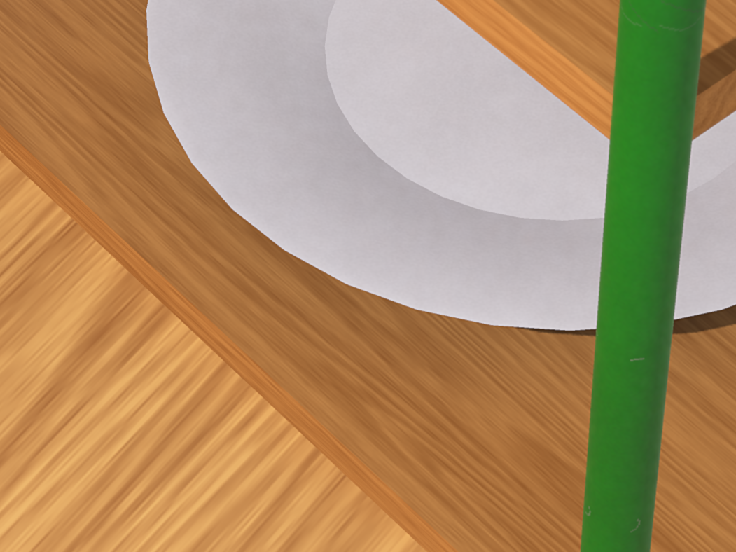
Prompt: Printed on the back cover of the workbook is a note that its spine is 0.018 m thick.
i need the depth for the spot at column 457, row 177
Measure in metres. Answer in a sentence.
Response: The range from the camera to the spot at column 457, row 177 is 0.7 m.

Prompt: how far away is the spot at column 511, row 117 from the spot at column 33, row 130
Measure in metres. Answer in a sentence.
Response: Measured point to point, the spot at column 33, row 130 and the spot at column 511, row 117 are 0.11 m apart.

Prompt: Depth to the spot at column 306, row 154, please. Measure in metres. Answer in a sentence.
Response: The camera is separated from the spot at column 306, row 154 by 0.69 m.

